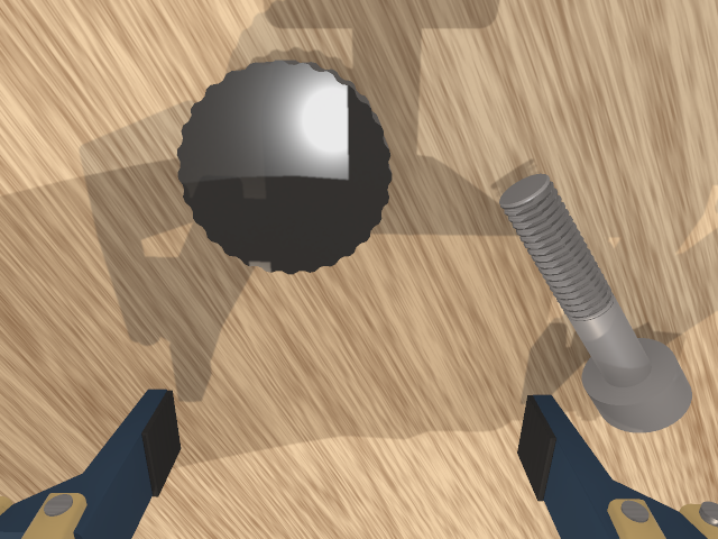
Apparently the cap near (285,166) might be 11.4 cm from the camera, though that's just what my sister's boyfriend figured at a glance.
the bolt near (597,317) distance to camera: 11.2 cm
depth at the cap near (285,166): 9.3 cm
